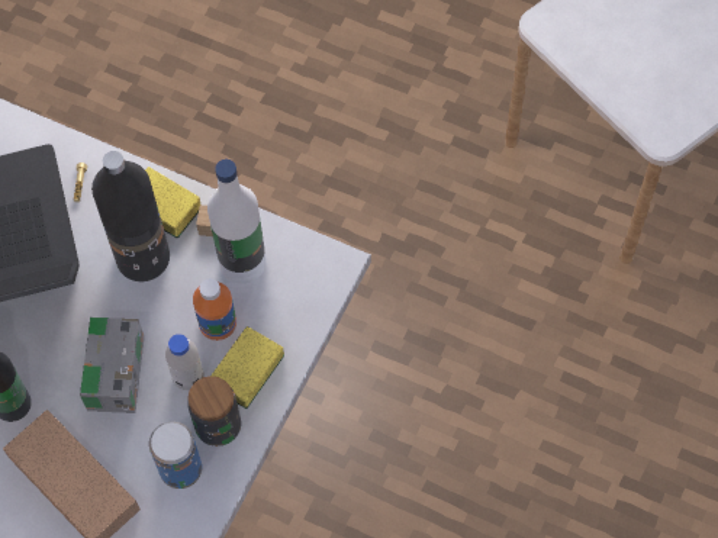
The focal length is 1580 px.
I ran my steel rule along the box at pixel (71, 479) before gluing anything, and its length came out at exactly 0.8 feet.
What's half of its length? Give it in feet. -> That would be 0.4 feet.
